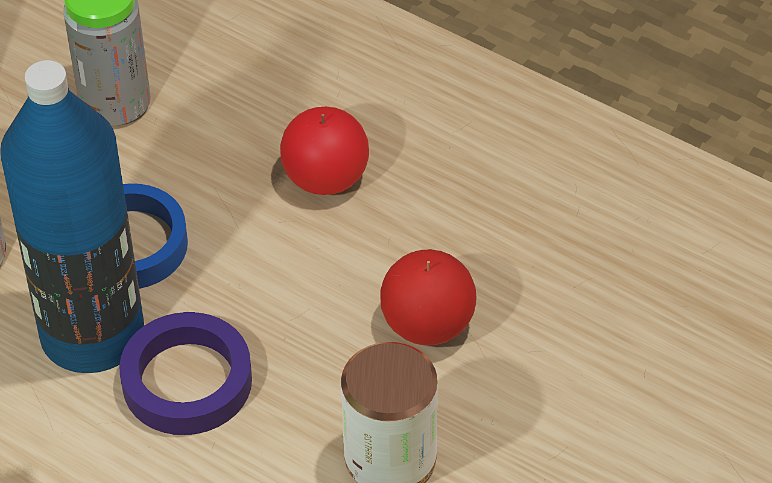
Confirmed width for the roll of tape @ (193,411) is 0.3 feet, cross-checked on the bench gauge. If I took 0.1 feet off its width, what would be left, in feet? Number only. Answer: 0.2
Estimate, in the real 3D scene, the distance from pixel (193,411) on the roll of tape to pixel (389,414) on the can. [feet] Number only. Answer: 0.5
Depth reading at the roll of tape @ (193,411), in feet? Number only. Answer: 5.2
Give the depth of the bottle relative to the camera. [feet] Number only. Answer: 4.9
